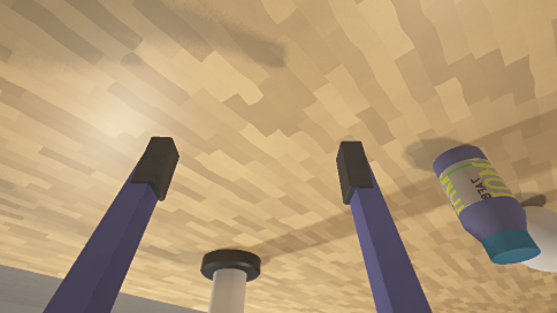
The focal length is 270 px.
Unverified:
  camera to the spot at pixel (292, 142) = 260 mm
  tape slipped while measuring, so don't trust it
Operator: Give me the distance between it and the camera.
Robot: It's 233 mm away.
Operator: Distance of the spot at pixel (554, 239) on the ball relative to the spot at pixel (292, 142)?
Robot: The distance is about 278 mm.
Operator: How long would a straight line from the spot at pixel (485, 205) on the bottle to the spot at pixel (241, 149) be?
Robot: Just about 195 mm.
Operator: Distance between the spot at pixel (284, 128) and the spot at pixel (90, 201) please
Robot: My estimate is 240 mm.
